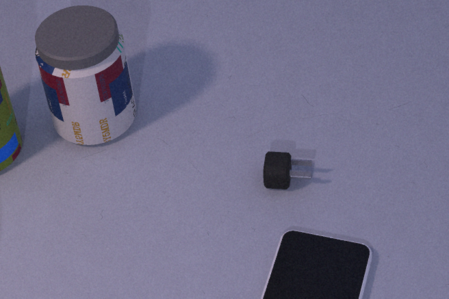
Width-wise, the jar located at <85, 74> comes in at 78 millimeters.
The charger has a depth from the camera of 902 millimeters.
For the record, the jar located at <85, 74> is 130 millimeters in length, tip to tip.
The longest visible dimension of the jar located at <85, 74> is 130 millimeters.
